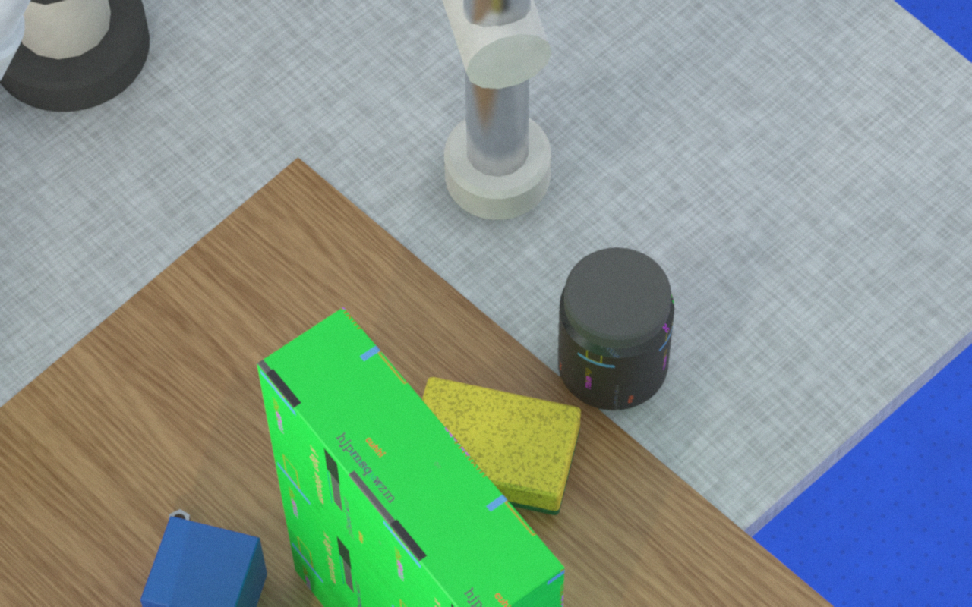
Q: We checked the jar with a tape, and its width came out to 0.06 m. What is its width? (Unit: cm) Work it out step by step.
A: Real size ≈ 6.0 cm (your figure)
There's nothing to calculate: the width is 6.0 cm.
